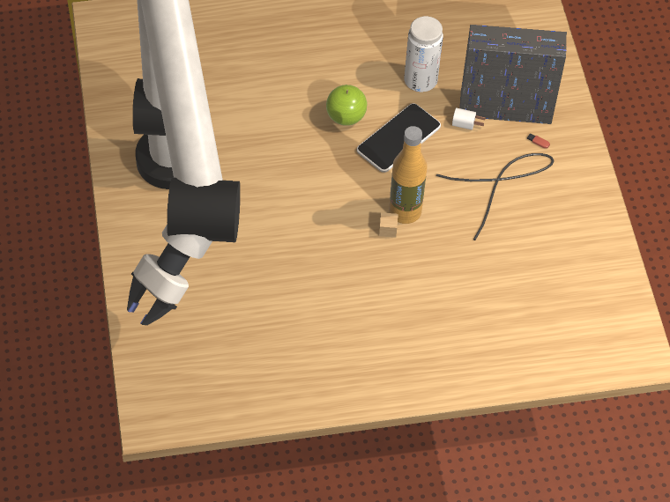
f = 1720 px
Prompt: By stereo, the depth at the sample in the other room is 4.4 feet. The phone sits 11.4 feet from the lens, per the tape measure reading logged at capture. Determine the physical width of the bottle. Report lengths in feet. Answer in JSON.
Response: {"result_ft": 0.2}

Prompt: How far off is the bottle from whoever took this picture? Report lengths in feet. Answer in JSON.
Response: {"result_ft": 10.6}

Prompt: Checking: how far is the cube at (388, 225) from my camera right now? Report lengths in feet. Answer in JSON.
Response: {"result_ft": 10.9}

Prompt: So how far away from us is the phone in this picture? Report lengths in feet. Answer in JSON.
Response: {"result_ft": 11.4}

